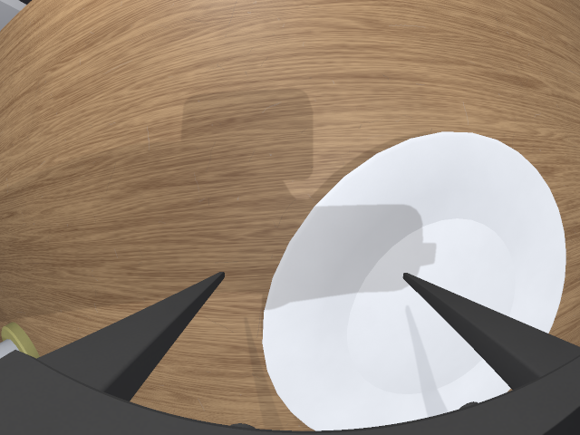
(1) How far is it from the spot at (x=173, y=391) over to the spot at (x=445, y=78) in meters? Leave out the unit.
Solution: 0.335
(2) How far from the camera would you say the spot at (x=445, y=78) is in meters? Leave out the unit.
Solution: 0.145
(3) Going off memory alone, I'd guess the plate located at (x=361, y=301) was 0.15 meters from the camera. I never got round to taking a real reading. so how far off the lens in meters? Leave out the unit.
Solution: 0.161
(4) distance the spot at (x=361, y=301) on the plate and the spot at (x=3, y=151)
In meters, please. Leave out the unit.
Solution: 0.409
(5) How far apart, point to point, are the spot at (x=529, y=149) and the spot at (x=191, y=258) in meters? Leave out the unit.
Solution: 0.277
